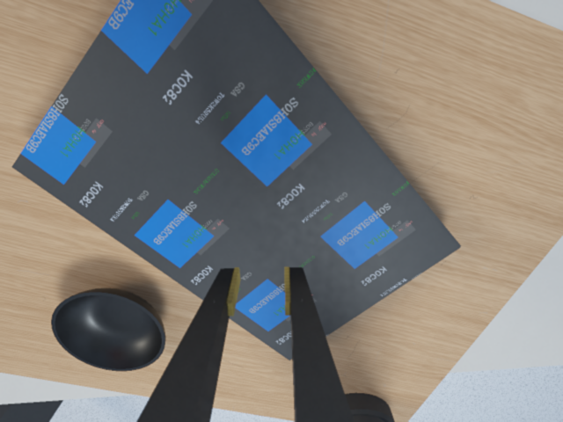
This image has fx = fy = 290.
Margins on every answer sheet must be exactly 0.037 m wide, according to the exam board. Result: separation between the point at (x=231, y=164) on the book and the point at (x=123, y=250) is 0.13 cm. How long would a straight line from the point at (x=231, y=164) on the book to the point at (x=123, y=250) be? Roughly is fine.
It looks closer to 0.13 m, so I'd double-check that 0.13 cm.
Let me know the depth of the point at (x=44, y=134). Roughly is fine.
0.17 m
